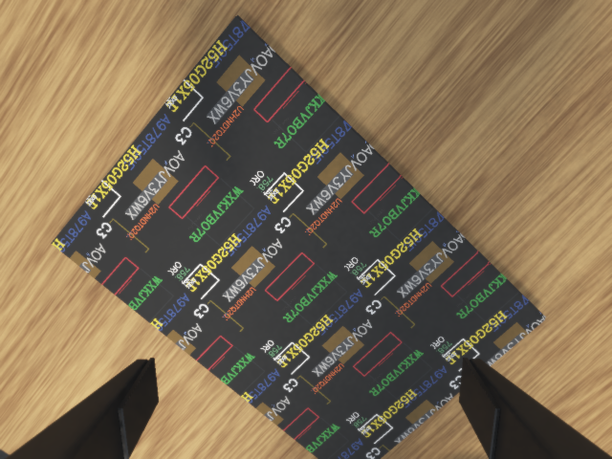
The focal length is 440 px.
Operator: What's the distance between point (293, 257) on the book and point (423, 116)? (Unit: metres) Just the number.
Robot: 0.097
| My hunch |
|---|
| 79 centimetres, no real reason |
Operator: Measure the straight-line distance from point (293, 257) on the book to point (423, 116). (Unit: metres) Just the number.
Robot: 0.097
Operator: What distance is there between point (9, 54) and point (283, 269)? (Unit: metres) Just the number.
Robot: 0.173
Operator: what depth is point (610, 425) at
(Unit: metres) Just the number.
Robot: 0.26
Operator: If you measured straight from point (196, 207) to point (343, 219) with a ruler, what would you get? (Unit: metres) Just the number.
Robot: 0.075
